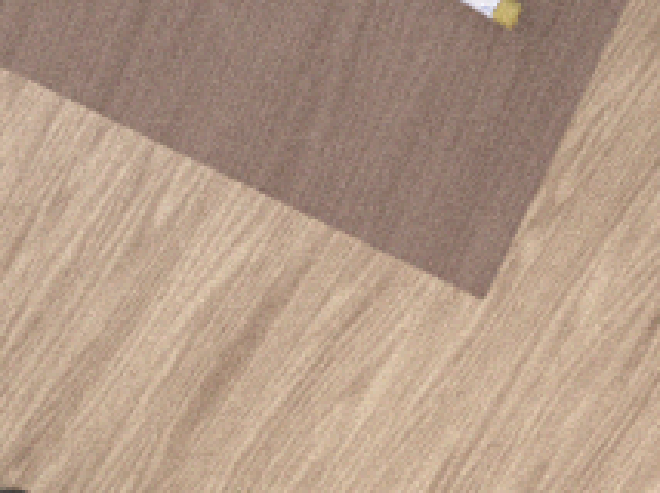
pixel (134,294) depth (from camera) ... 56.8 cm
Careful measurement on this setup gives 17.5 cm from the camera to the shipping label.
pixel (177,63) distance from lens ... 55.5 cm
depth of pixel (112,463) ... 57.5 cm
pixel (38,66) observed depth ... 57.9 cm
